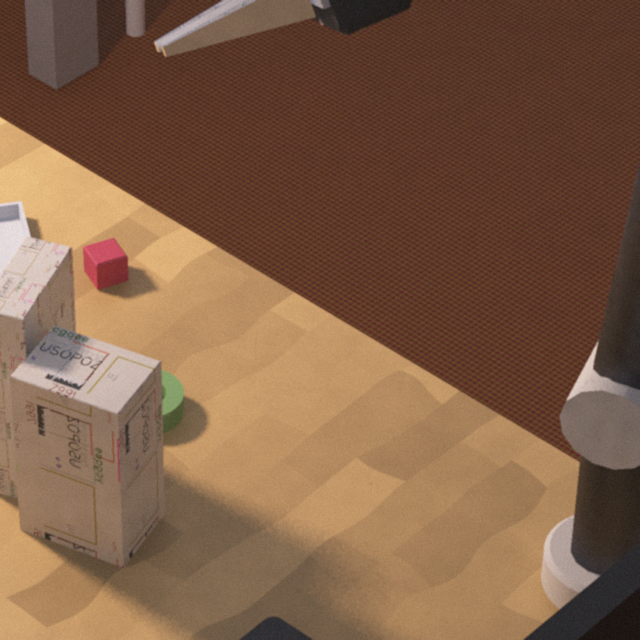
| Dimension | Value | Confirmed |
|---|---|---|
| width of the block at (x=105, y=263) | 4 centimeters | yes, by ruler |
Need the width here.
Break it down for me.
True size: about 4.0 cm, as given
So the width is 4.0 cm.
